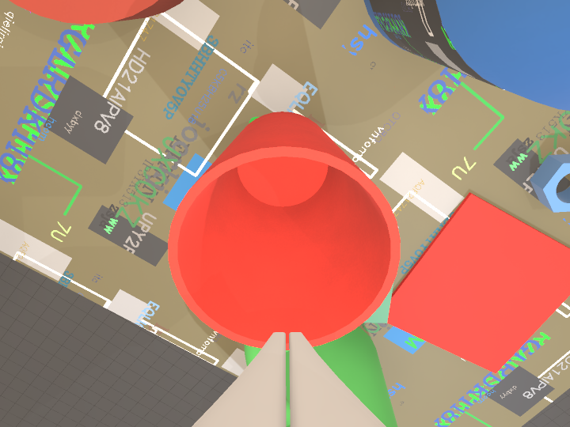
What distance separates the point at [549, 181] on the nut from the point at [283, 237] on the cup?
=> 5.2 inches
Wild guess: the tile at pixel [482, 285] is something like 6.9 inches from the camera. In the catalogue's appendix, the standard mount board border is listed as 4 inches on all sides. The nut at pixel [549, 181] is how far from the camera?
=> 9 inches
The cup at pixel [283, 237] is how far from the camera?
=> 8.6 inches
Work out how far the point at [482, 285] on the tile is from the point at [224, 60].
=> 7.3 inches
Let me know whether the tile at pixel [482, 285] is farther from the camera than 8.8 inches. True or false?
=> True
